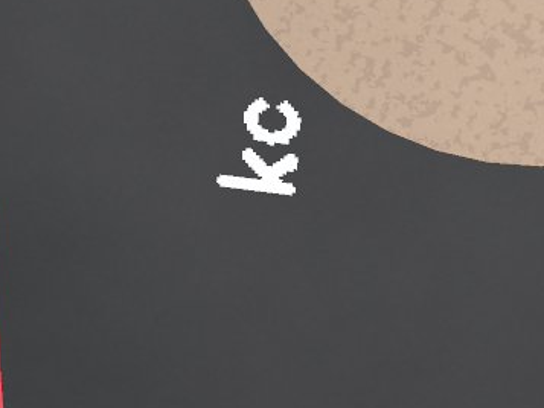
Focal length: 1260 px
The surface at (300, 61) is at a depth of 6.8 inches.
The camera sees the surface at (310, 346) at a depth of 8 inches.
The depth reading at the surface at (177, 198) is 7.6 inches.
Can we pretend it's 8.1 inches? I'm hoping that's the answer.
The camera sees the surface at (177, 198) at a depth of 7.6 inches.
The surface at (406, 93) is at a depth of 6.8 inches.
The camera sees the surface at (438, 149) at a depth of 6.9 inches.
